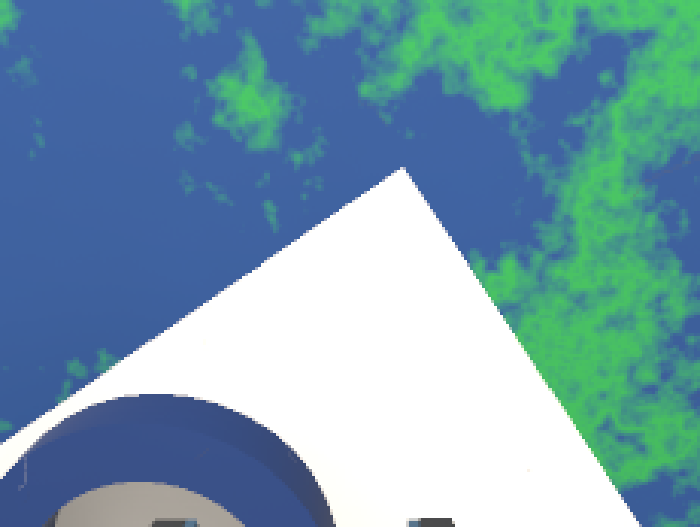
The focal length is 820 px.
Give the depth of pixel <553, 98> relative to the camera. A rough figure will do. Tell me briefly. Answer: About 23 centimetres from the camera.
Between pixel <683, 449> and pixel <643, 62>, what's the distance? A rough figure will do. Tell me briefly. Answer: ~12 centimetres
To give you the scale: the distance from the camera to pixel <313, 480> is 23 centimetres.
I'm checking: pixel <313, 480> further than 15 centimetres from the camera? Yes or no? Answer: Yes
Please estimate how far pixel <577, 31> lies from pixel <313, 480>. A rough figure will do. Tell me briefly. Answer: 14 centimetres
